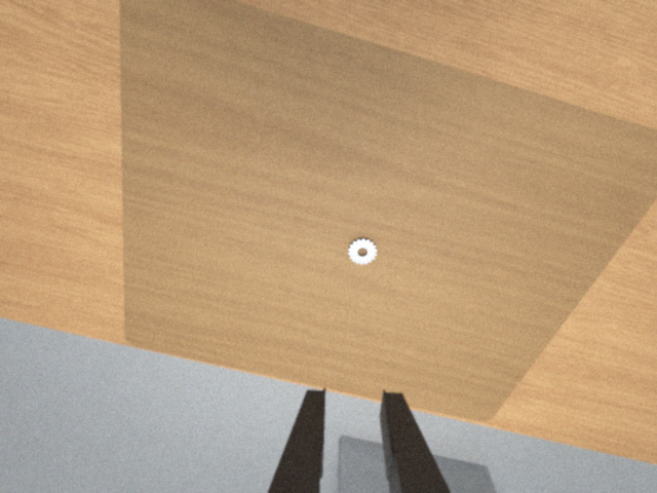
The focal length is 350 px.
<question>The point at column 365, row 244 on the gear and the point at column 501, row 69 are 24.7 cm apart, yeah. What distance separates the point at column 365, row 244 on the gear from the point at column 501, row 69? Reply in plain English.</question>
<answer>Measured point to point, the point at column 365, row 244 on the gear and the point at column 501, row 69 are 24.7 cm apart.</answer>
